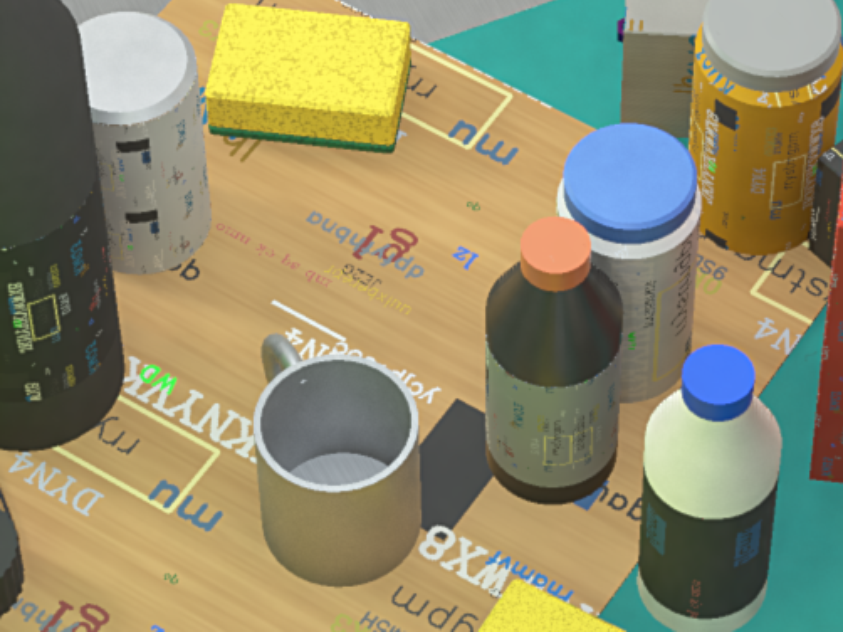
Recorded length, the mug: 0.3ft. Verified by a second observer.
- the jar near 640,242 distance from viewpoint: 4.9ft
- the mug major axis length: 0.3ft
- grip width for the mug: 0.2ft
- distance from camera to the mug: 5.1ft
